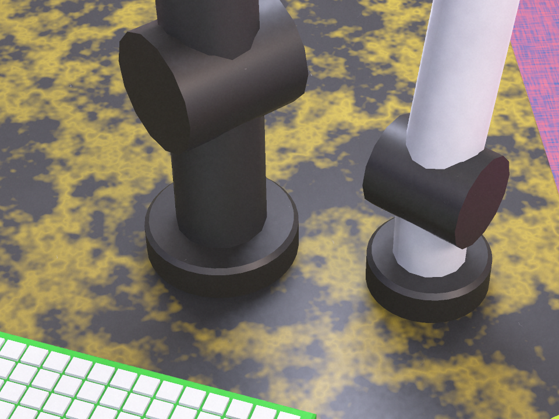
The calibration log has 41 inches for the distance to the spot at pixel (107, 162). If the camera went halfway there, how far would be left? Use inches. That would be 20.5 inches.
